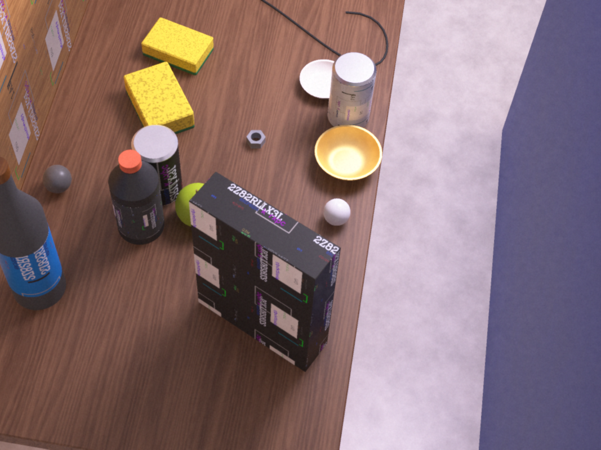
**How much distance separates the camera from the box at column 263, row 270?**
1.28 m

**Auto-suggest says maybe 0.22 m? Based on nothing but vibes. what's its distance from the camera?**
1.28 m

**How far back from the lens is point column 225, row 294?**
1.41 m

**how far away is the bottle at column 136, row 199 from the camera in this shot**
1.43 m

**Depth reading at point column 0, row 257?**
1.36 m

